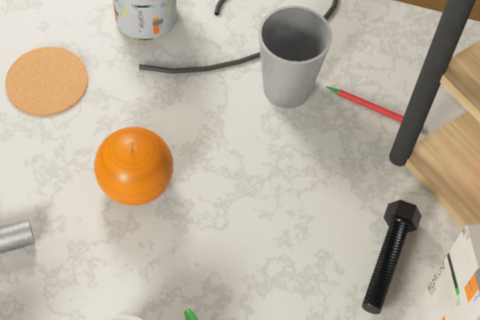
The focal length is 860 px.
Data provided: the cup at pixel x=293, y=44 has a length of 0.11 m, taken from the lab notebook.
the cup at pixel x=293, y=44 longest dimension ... 0.11 m
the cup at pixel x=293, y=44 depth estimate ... 0.93 m
